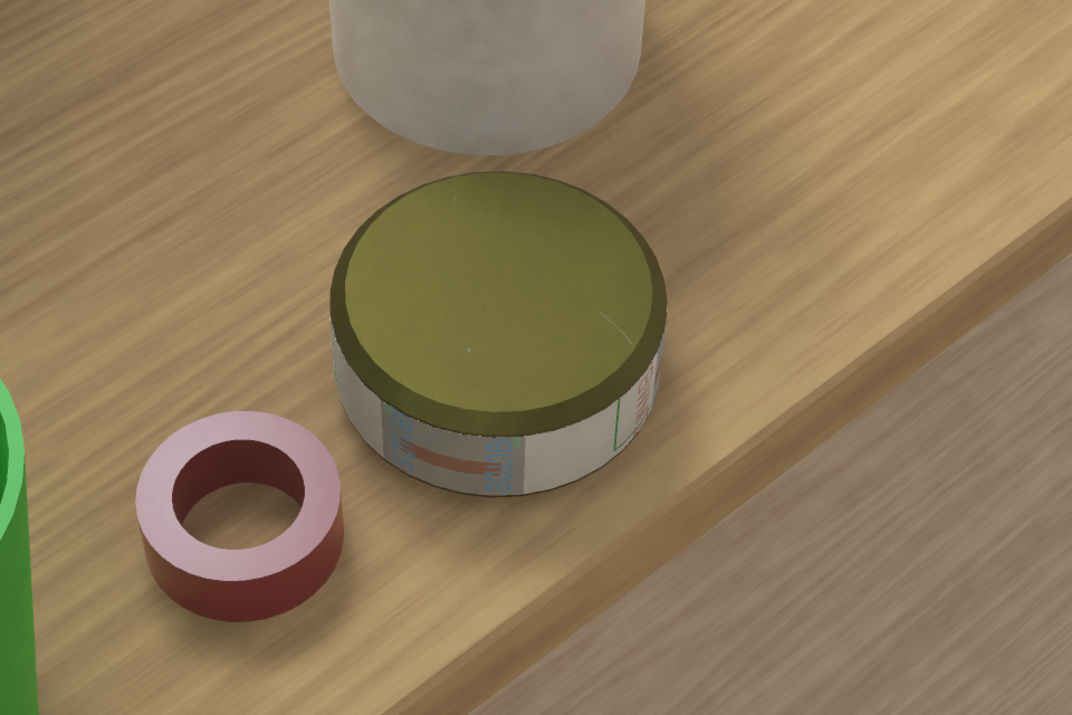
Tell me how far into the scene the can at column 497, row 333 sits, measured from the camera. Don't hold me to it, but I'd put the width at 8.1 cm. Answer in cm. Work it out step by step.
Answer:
Actual size: about 8.2 cm
Endpoints: (332, 334), (663, 334)
Size in pixels = 663 - 332 = 331 px
Focal length: about 2250 px
Distance from the camera = focal length * actual size / size in pixels = 2250 * 8.2 / 331 = 55.7 cm
